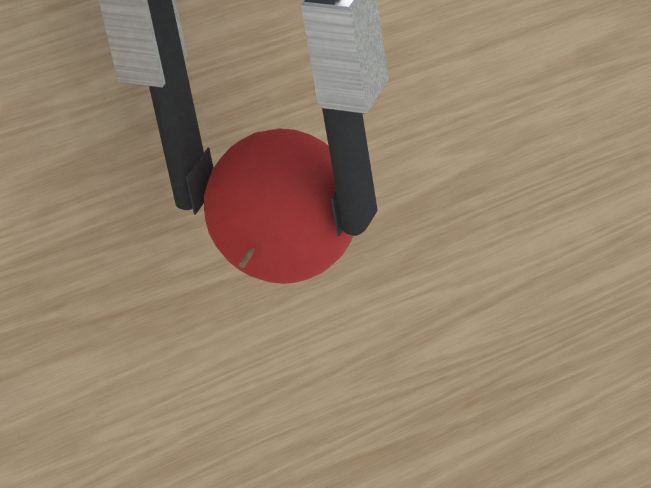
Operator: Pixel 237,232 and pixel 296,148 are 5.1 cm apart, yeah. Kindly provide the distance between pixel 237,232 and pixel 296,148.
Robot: 5.1 cm.
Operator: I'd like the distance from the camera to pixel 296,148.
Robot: Approx. 111.7 cm.
